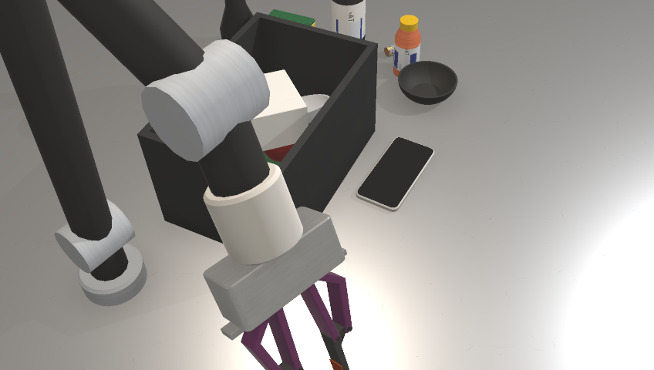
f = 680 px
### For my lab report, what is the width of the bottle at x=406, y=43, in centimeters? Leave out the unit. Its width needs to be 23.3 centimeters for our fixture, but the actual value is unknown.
4.3

